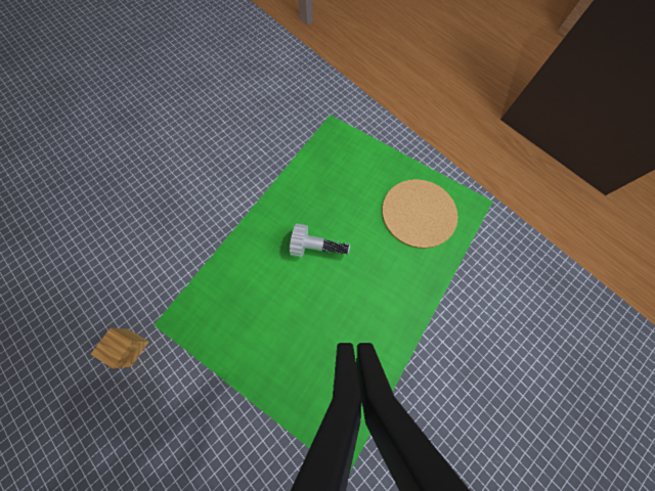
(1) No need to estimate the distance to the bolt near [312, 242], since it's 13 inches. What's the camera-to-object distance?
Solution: 13 inches
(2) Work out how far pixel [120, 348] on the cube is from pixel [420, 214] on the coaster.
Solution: 14.7 inches
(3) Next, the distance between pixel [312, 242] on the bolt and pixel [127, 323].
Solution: 9.2 inches
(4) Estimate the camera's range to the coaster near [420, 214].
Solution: 14.5 inches
